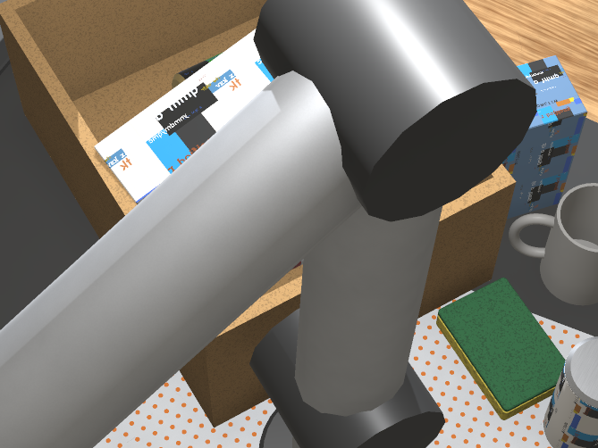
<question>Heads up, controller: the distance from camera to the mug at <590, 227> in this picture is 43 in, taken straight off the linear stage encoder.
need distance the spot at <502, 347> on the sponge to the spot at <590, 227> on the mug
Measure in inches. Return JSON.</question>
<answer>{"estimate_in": 4.9}</answer>
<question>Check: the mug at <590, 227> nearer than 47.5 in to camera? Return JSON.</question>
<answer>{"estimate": true}</answer>
